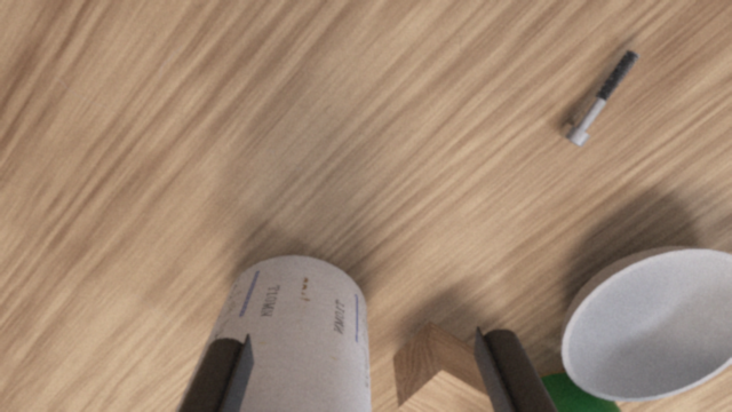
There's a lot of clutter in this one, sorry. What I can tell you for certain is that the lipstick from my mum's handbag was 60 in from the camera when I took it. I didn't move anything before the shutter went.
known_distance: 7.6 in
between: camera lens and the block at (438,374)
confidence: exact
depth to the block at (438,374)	7.6 in
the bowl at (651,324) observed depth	8.8 in
